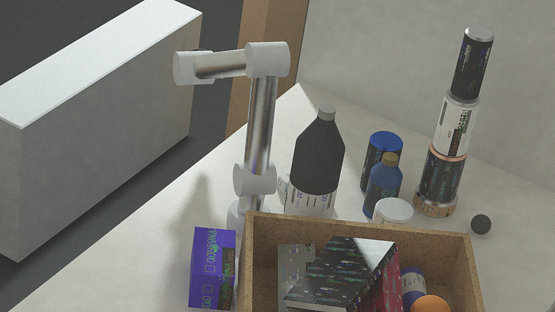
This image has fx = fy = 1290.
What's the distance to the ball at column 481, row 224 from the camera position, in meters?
Depth: 2.46m.
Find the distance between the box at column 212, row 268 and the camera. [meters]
Close to 2.18m.
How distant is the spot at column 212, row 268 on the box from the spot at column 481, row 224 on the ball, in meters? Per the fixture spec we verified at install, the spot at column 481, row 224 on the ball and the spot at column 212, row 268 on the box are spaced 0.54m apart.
0.54m
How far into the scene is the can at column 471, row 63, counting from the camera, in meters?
The camera is 2.17m from the can at column 471, row 63.
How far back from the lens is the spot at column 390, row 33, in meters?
Depth: 2.51m.
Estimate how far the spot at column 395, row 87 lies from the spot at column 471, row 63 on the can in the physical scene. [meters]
I get 0.4m.
